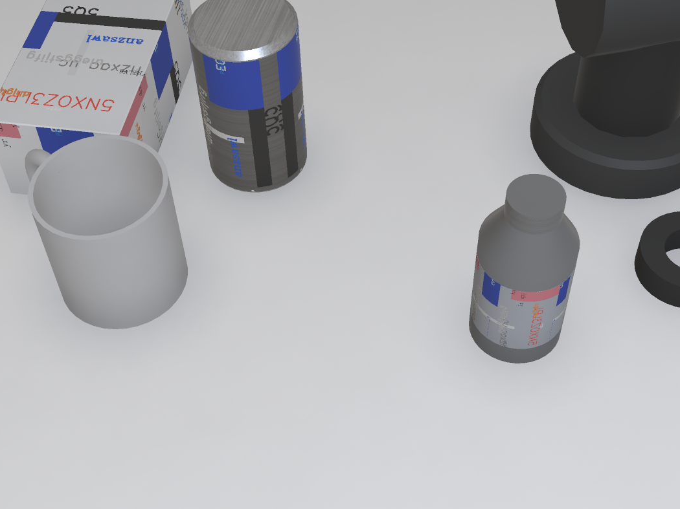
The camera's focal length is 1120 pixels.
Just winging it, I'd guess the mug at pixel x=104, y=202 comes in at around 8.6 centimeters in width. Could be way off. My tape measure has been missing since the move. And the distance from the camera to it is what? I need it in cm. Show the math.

Real span ≈ 7.8 cm
Opposite edges: (44, 246), (177, 218)
Span in the image = sqrt((177 - 44)^2 + (246 - 218)^2) = 136 px
Depth = focal length * real span / span in the image = 1120 * 7.8 / 136 = 64.2 cm
